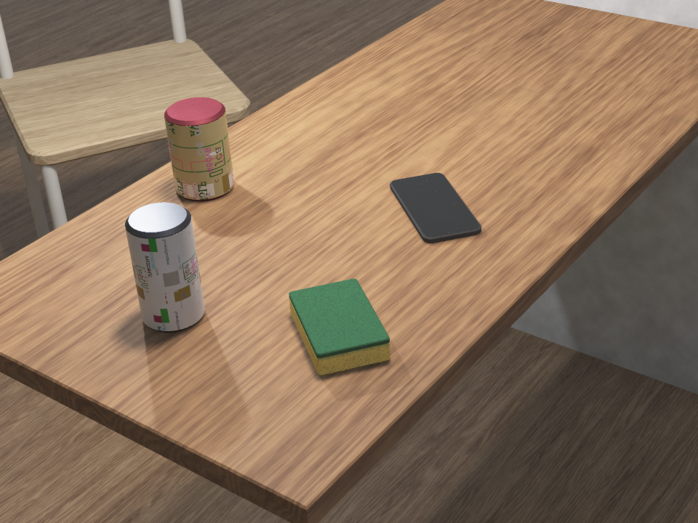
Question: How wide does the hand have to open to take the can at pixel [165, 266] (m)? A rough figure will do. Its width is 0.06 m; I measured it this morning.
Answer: 0.06 m

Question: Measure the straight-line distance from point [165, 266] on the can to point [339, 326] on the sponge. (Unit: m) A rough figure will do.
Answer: ~0.17 m

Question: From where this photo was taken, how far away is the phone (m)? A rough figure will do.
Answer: ~1.26 m

